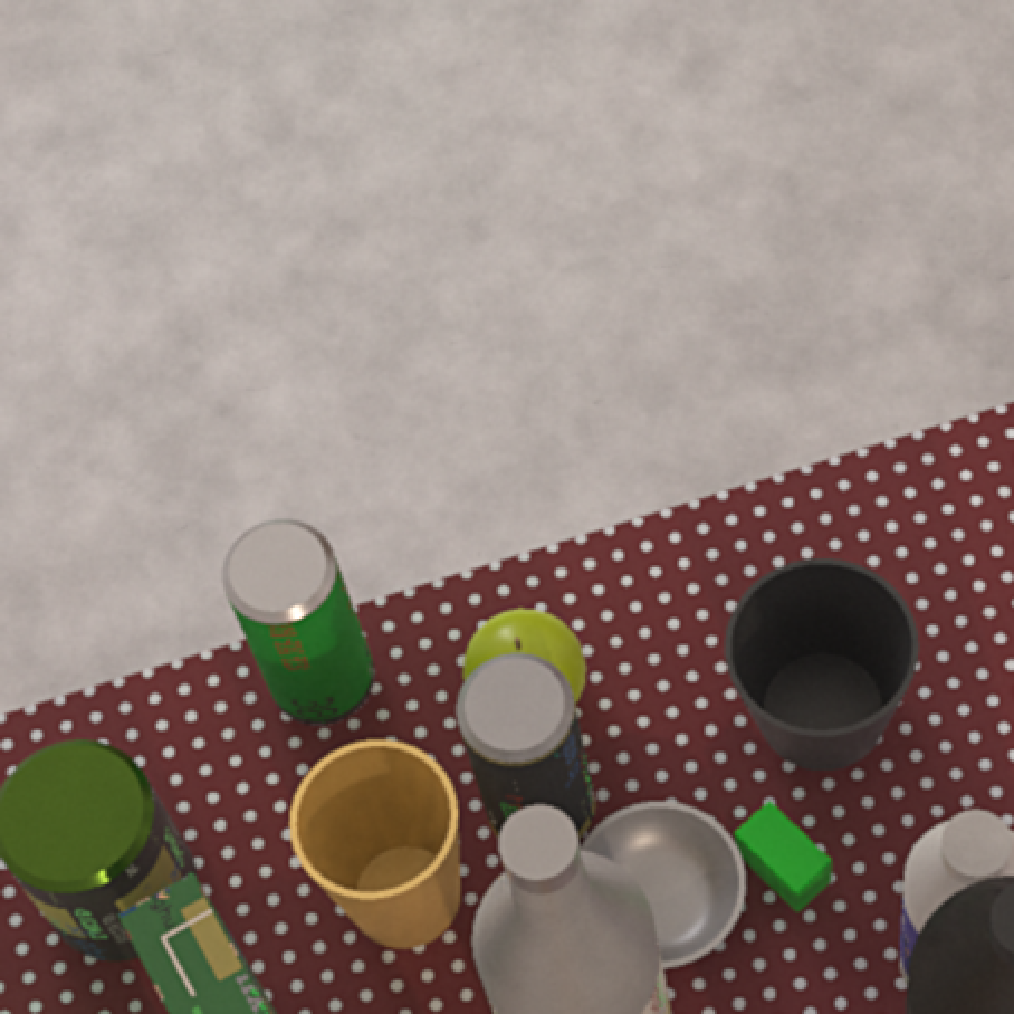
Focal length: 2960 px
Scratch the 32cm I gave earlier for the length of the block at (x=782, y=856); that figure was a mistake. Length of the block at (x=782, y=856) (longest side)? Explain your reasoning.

Depth ~ 140.7 cm
Endpoints: (749, 821), (818, 891)
Size in pixels = sqrt((818 - 749)**2 + (891 - 821)**2) = 98 px
Physical size = depth * size in pixels / focal length = 140.7 * 98 / 2960 = 4.7 cm
